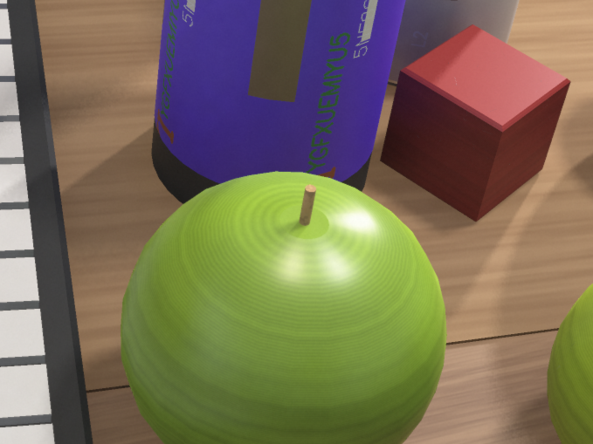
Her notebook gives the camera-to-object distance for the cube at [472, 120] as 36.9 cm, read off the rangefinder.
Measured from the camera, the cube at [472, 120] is 36.9 cm away.
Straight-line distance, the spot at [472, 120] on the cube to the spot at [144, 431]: 11.6 cm.
